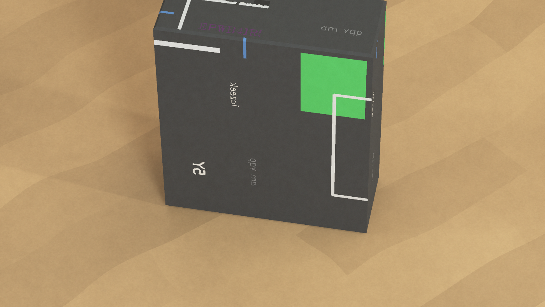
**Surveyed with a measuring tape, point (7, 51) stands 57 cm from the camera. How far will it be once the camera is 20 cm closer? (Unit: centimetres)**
Going by the figure you gave, it's 37 cm.

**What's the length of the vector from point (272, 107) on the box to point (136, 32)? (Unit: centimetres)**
I get 9.5 cm.

